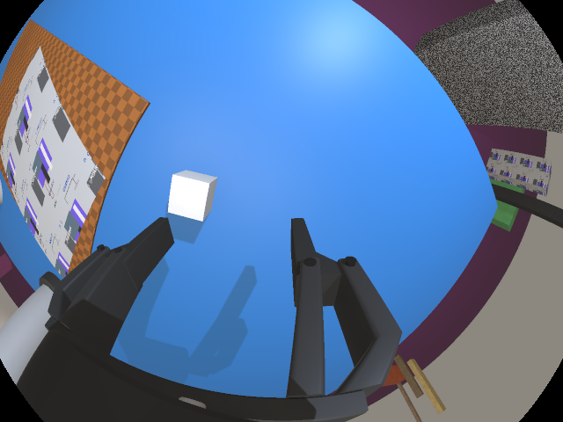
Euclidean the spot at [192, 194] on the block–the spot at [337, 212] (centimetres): 11.7
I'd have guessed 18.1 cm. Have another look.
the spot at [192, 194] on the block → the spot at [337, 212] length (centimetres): 11.7
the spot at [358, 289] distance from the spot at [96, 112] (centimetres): 23.1
